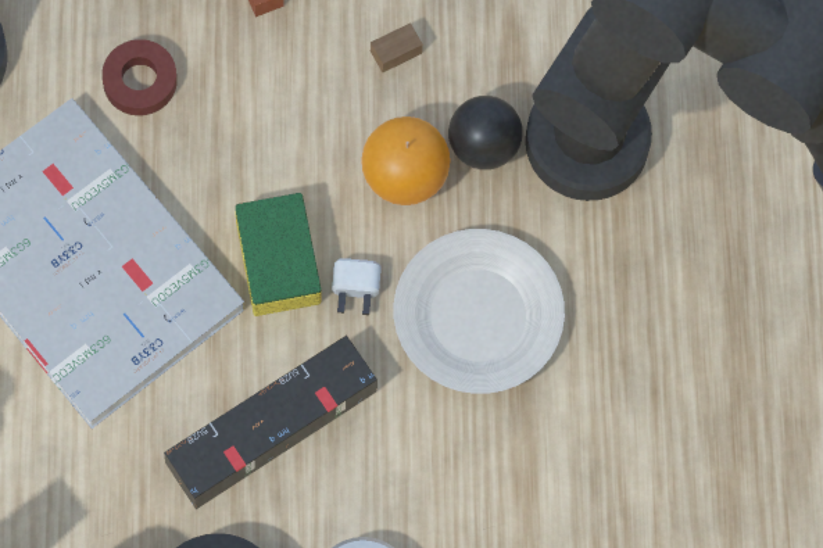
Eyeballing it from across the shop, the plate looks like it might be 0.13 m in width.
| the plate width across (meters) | 0.15 |
